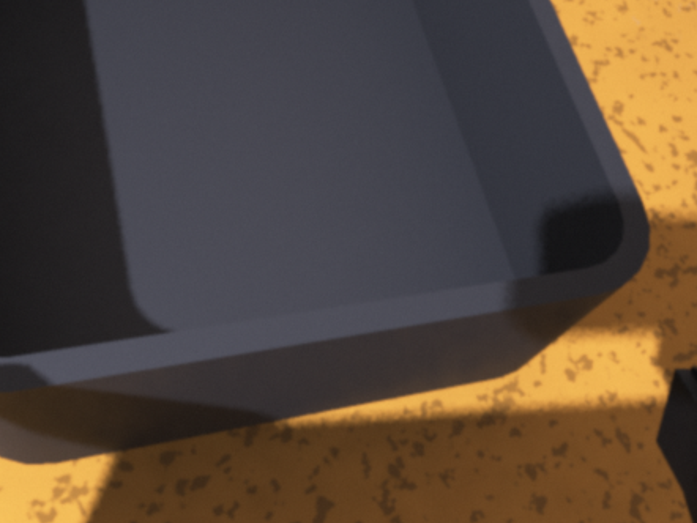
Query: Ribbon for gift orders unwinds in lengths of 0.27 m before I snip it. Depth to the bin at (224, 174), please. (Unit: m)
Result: 0.206 m
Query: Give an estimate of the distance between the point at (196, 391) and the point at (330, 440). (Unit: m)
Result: 0.049 m
